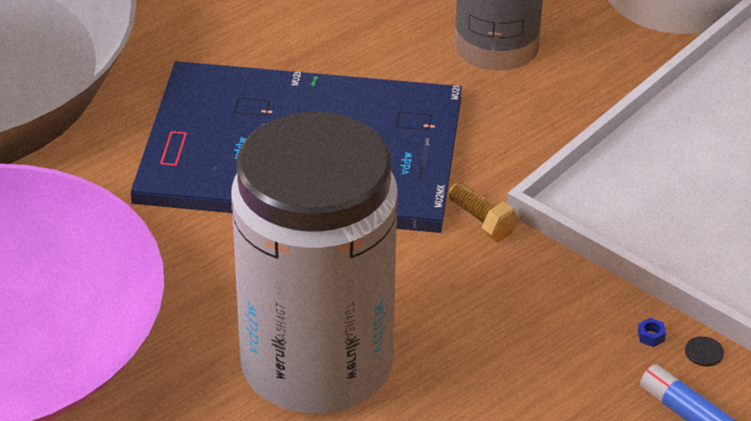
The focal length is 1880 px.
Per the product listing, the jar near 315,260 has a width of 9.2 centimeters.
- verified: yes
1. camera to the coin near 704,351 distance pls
~117.6 centimeters
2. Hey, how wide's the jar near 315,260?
9.2 centimeters
